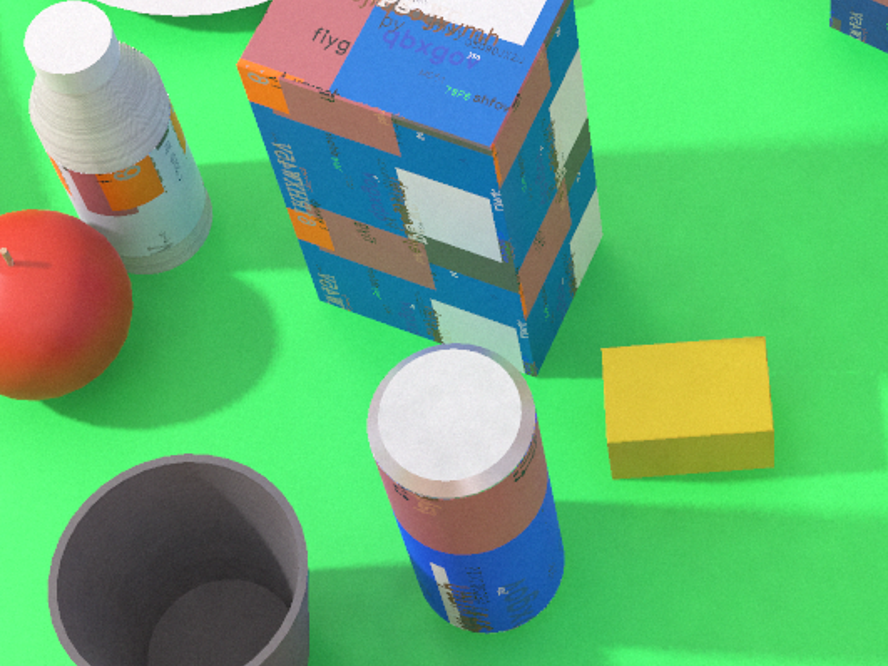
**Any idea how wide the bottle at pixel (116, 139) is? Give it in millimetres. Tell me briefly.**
Roughly 47 millimeters.

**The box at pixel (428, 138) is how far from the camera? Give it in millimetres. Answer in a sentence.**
The depth is 786 millimeters.

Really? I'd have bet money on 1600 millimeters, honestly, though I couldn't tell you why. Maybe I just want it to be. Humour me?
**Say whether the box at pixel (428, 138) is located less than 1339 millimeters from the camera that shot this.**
Yes.

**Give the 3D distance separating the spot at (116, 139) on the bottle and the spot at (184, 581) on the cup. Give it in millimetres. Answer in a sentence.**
That's roughly 159 millimeters.

